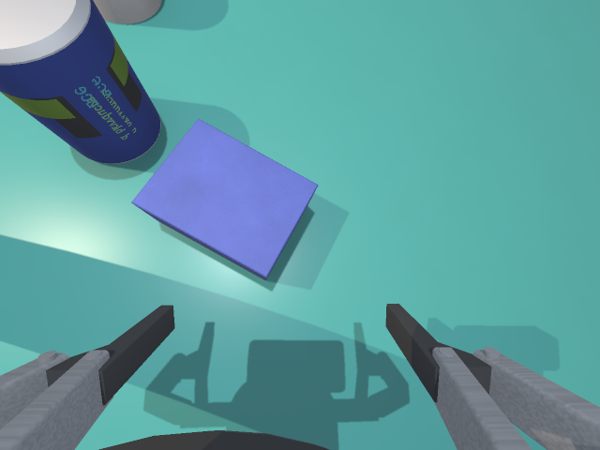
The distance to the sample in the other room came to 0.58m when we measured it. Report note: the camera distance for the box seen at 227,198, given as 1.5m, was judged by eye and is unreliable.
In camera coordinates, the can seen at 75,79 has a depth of 0.147m.
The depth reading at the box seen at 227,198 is 0.182m.
